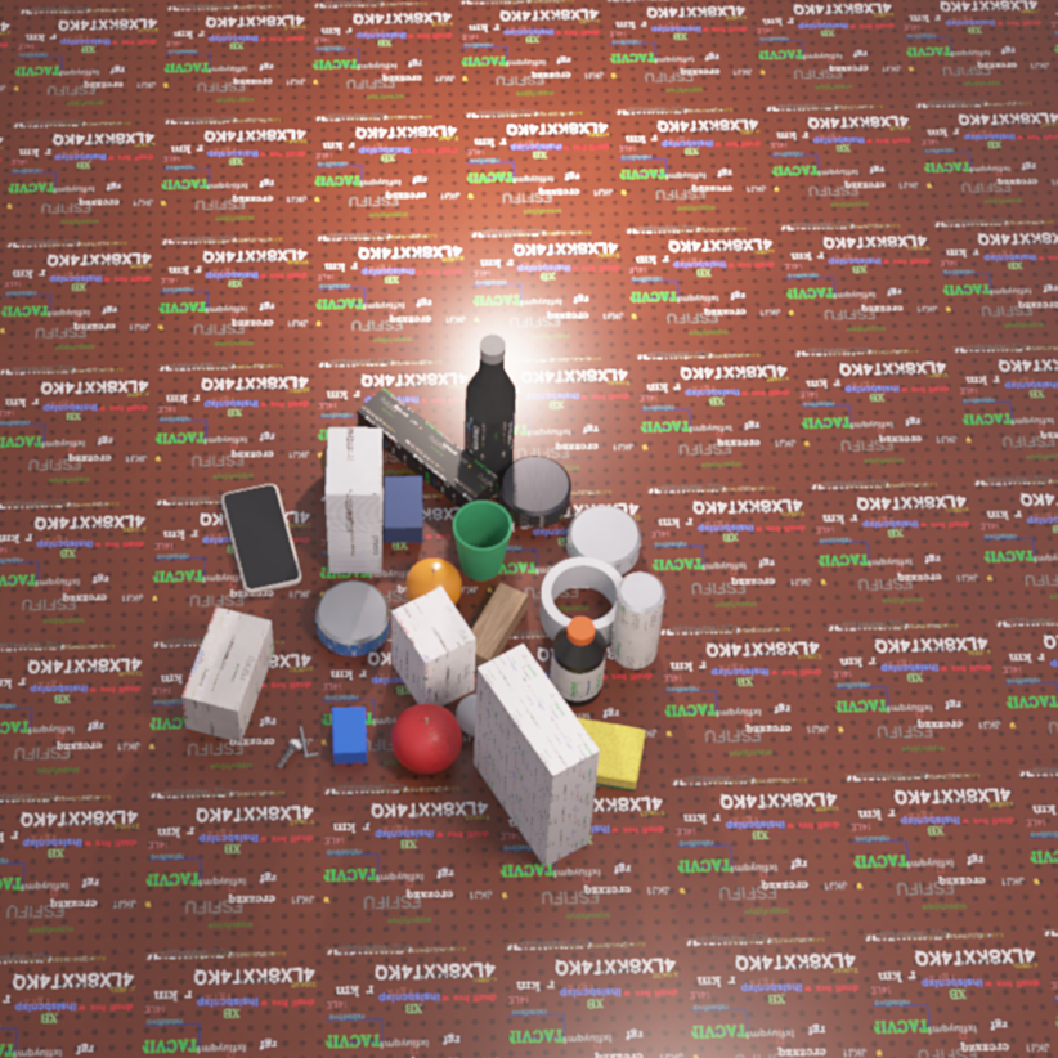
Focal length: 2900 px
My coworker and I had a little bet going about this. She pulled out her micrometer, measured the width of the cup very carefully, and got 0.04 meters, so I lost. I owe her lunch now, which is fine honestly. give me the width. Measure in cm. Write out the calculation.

Real size ~ 4.0 cm, as given
So the width is 4.0 cm.
